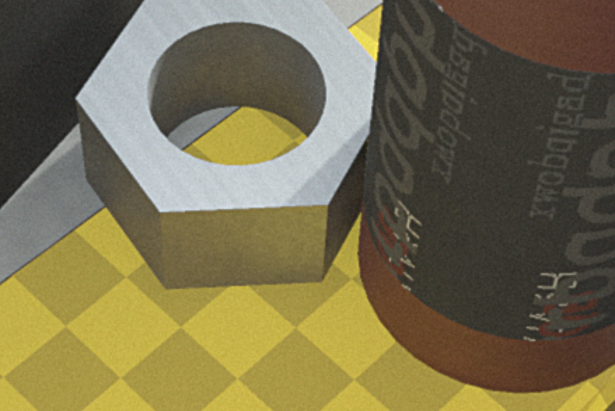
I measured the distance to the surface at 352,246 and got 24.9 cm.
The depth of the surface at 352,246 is 24.9 cm.
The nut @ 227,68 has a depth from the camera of 25.3 cm.
